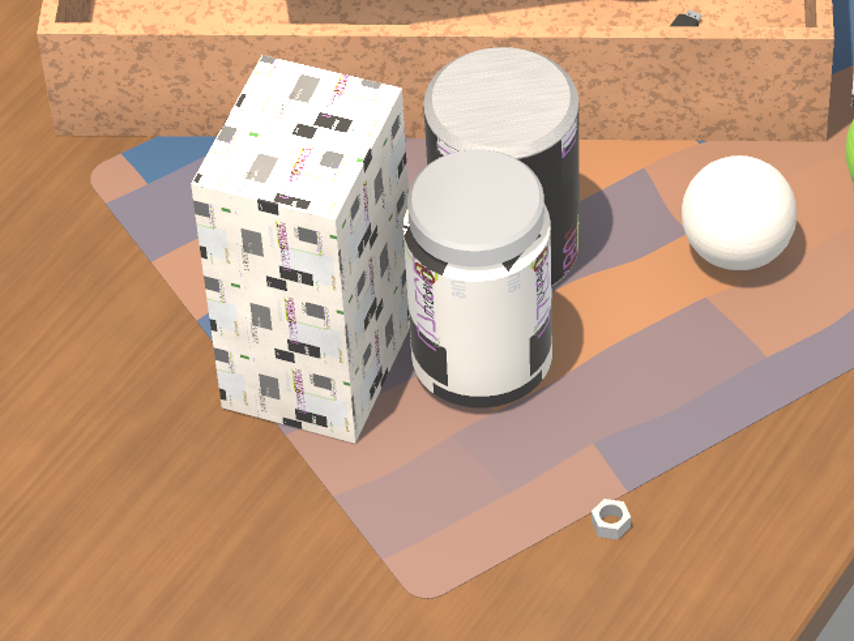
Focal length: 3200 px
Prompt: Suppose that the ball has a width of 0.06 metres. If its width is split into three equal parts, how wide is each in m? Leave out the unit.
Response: 0.02

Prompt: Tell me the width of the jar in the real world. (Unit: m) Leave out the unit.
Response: 0.07

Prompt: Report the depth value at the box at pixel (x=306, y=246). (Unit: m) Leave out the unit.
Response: 1.55

